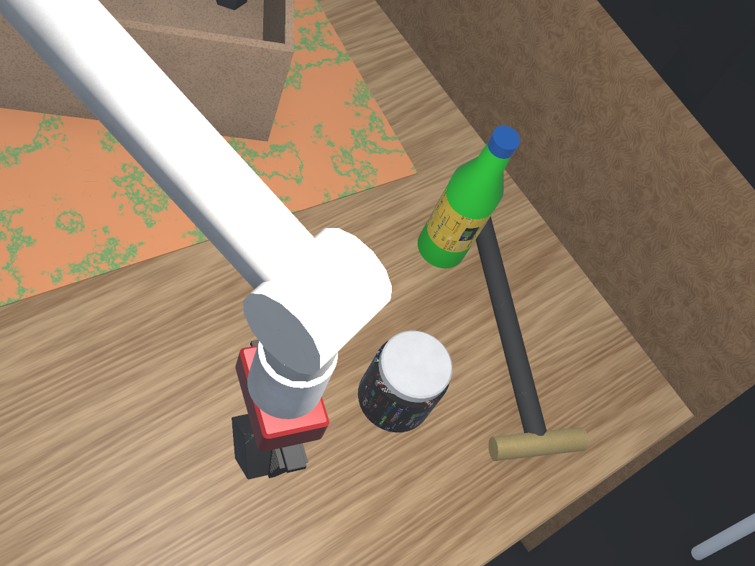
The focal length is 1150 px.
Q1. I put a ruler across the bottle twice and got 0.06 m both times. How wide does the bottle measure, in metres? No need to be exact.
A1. 0.06 m wide.

